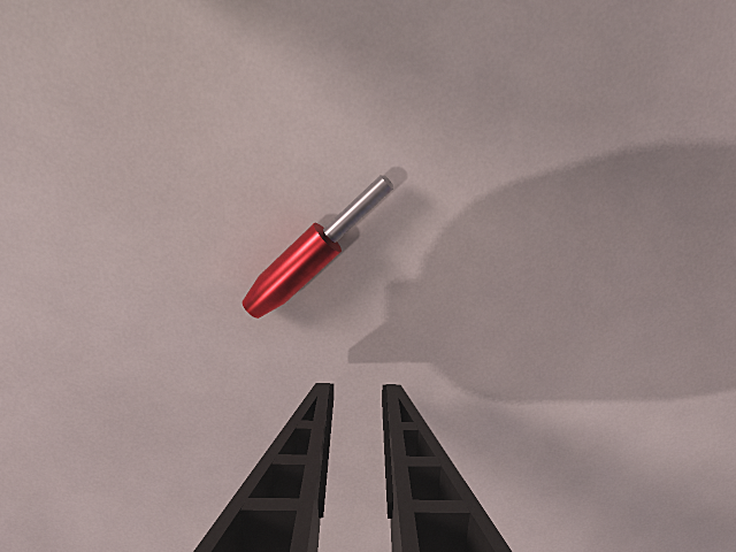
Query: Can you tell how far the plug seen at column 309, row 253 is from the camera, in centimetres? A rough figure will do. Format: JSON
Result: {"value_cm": 11}
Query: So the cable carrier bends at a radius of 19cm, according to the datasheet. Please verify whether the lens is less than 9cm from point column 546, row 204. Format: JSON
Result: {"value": false}
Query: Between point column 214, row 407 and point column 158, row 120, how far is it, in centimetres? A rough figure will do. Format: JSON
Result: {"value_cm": 7}
